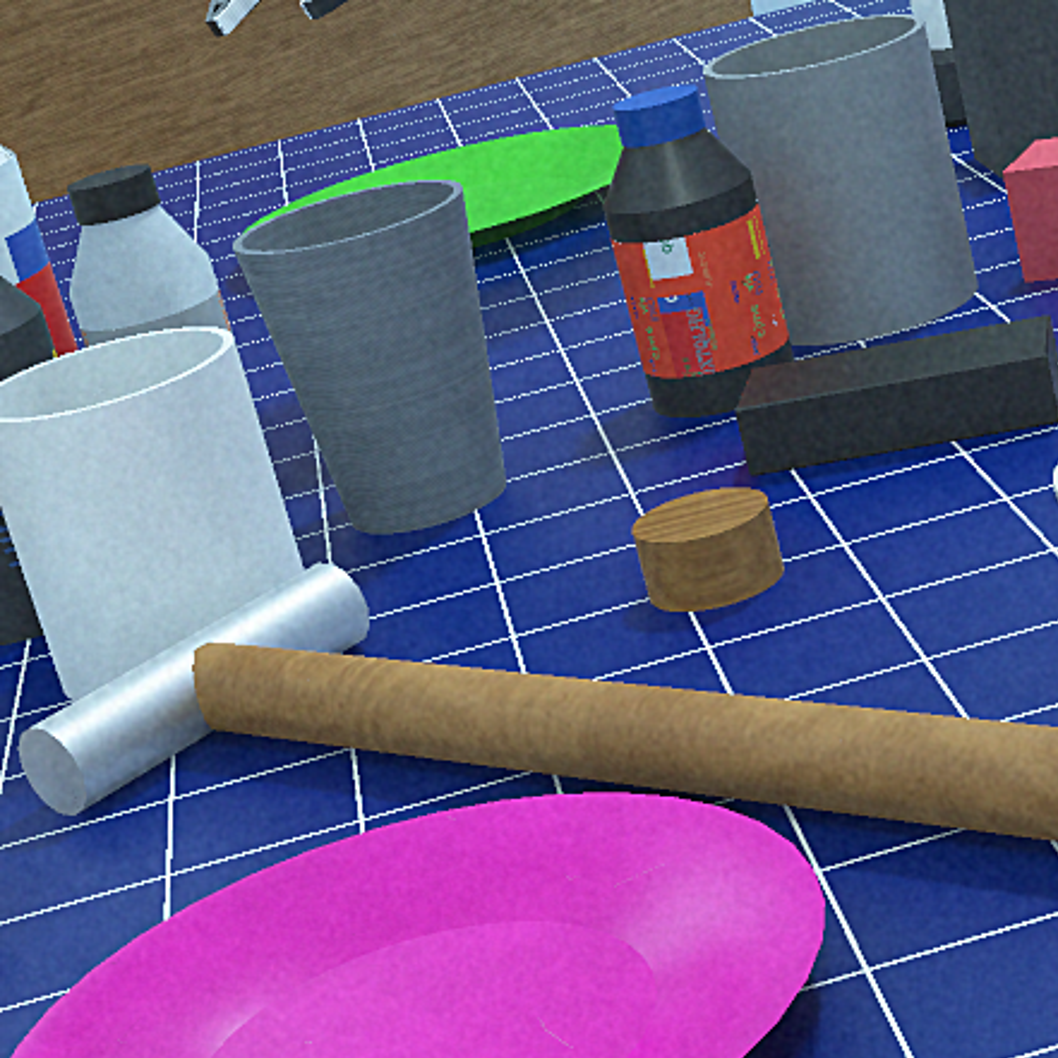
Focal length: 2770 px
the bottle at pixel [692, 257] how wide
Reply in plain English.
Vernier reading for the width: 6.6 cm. 6.6 cm
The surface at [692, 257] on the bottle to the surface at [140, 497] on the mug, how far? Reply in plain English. 29.4 cm
